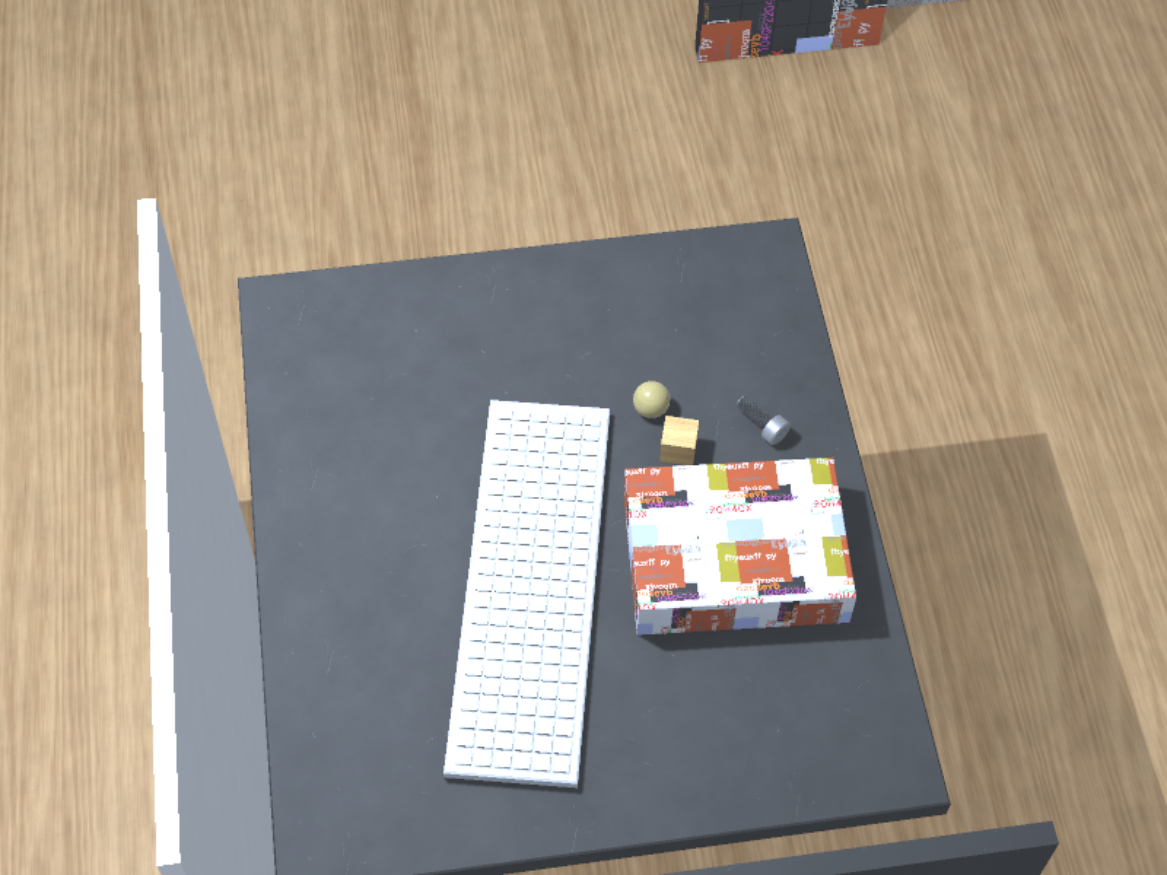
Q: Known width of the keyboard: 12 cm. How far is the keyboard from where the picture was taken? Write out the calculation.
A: True span ~ 12.0 cm (from the question)
Endpoints: (467, 588), (593, 599)
Apparent span = sqrt((593 - 467)**2 + (599 - 588)**2) = 126 px
Focal length ~ 1950 px
Distance from the camera = focal length * true span / apparent span = 1950 * 12.0 / 126 = 185.7 cm
